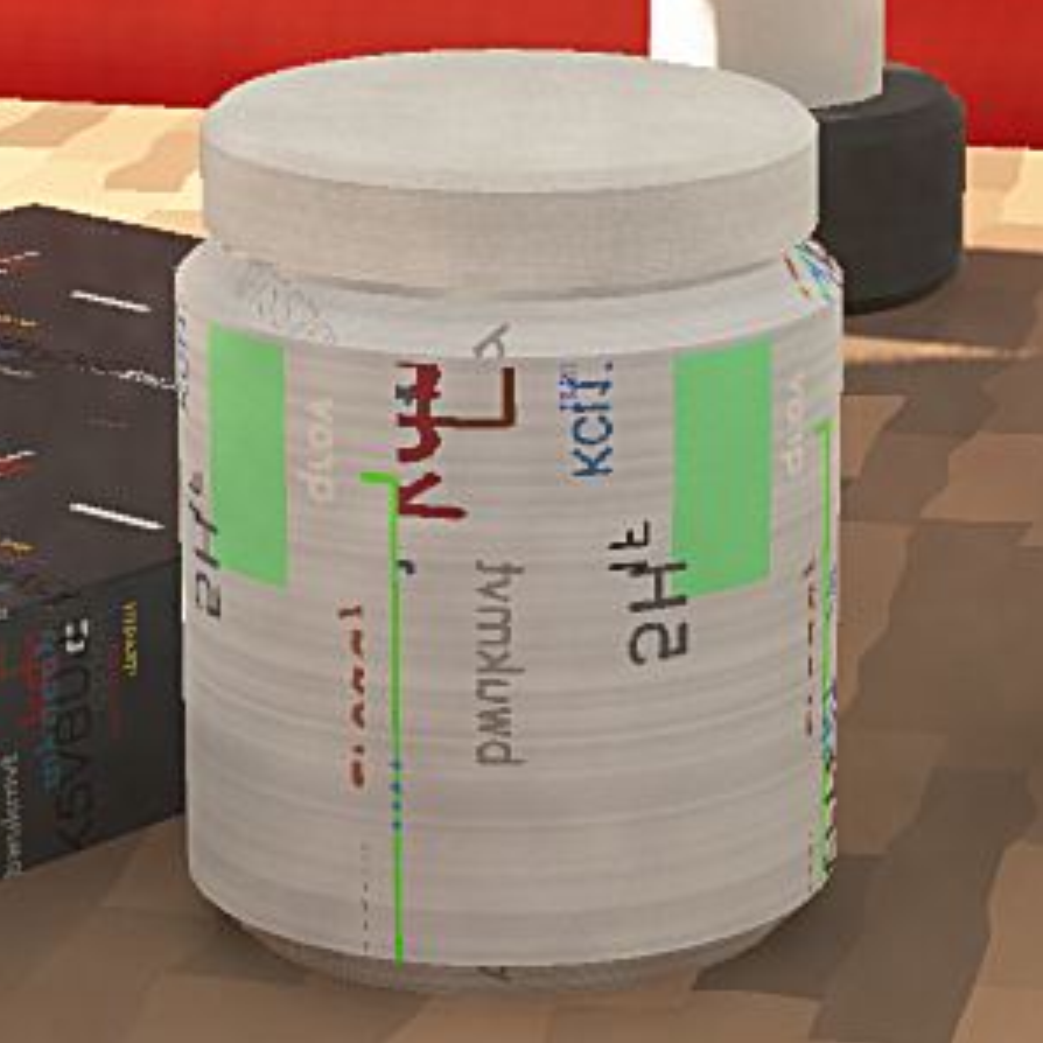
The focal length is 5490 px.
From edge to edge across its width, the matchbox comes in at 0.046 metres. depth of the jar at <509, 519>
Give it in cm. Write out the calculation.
Real size ≈ 7.6 cm
Endpoints: (183, 523), (838, 523)
Size in the image = 838 - 183 = 655 px
Depth = focal length × real size / size in the image = 5490 × 7.6 / 655 = 63.7 cm
